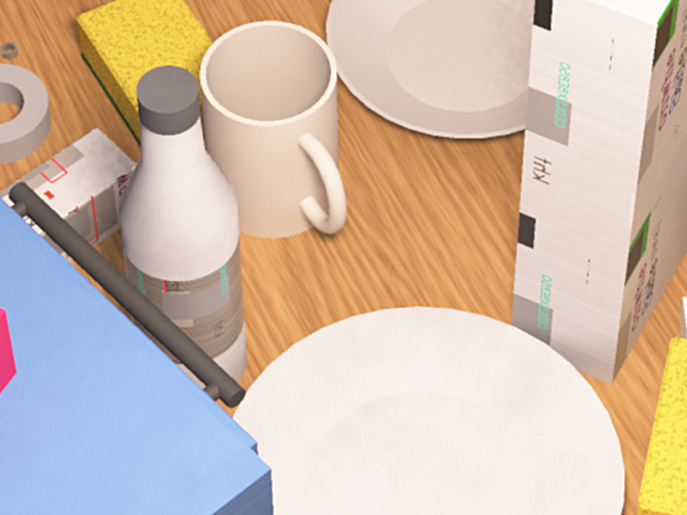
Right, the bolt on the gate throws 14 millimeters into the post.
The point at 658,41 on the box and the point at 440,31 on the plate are 380 millimeters apart.
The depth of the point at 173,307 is 1407 millimeters.
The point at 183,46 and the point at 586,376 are 305 millimeters apart.
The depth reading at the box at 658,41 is 1263 millimeters.
